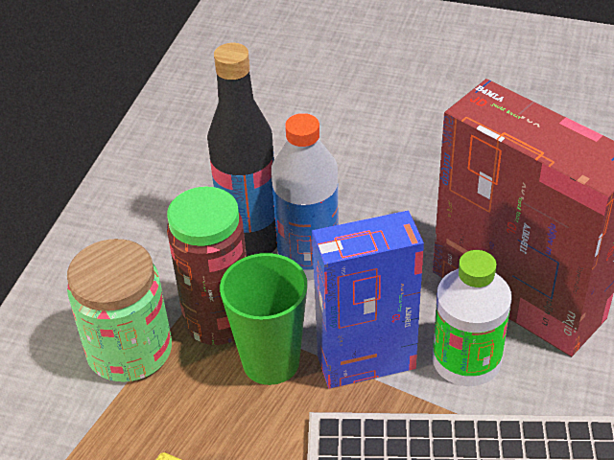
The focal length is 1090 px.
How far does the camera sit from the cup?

0.967 m

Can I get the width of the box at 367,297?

0.088 m

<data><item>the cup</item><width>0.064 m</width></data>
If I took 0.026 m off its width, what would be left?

0.038 m

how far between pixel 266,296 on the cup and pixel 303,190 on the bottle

0.1 m

